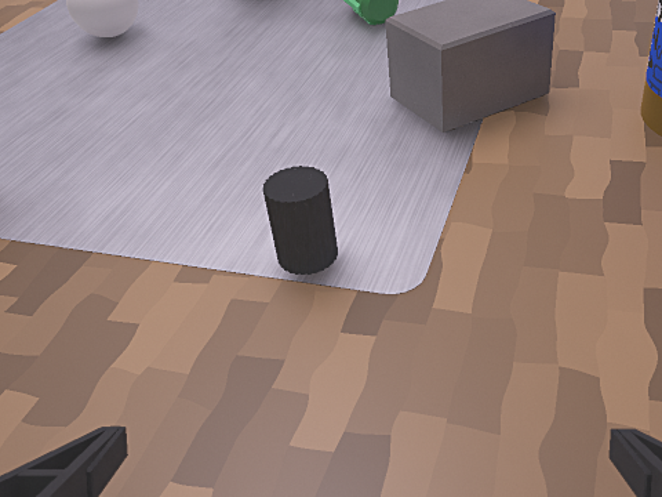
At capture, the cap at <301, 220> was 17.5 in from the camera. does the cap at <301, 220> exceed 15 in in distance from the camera Yes.
